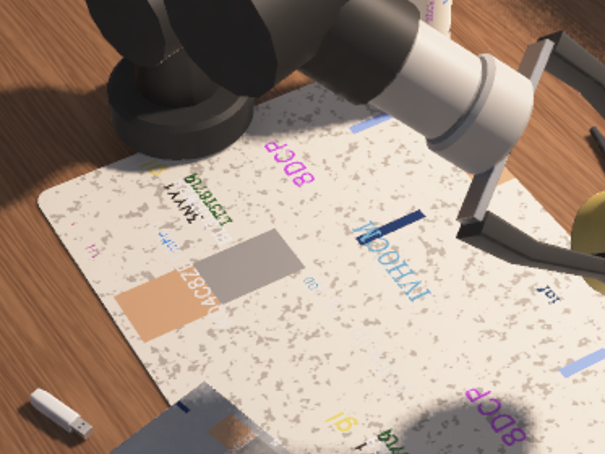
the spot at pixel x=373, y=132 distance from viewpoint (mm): 1308
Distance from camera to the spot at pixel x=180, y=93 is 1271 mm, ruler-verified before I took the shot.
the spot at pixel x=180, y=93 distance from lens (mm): 1271
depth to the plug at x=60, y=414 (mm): 1125
